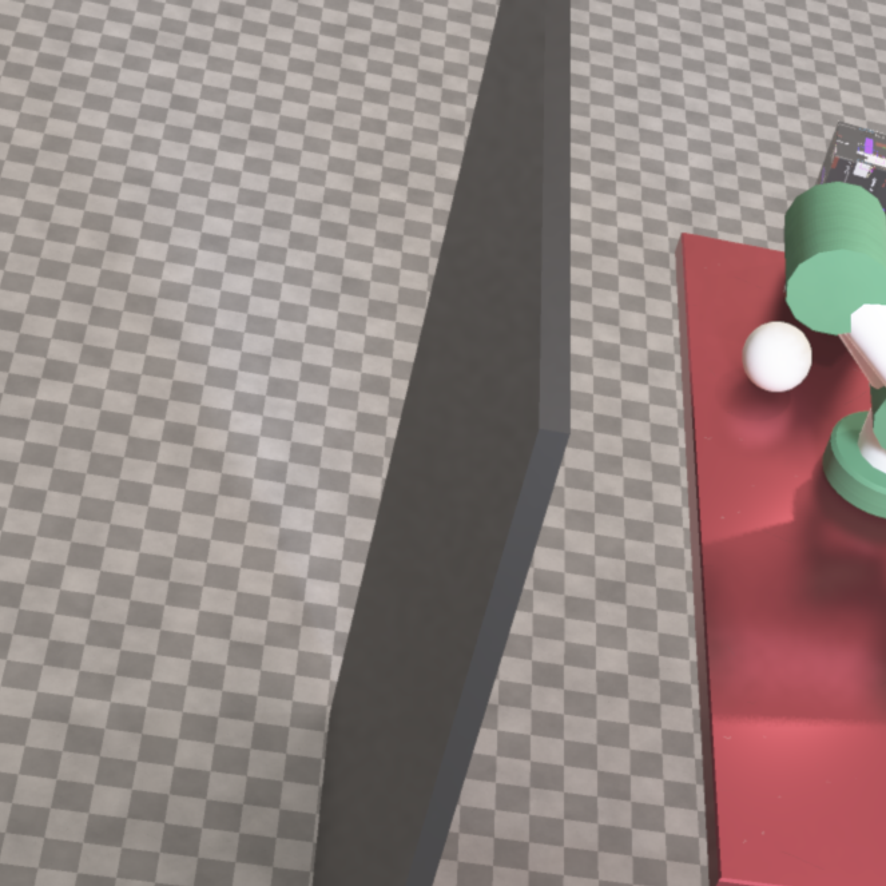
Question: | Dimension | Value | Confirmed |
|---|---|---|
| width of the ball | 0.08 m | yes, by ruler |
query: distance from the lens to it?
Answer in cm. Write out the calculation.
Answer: Physical size ≈ 8.0 cm (from the question)
Edge pixels: (742, 356), (810, 356)
Size in the image = 810 − 742 = 68 px
Focal length ≈ 2340 px
Depth = focal length × physical size ÷ size in the image = 2340 × 8.0 ÷ 68 = 275.3 cm
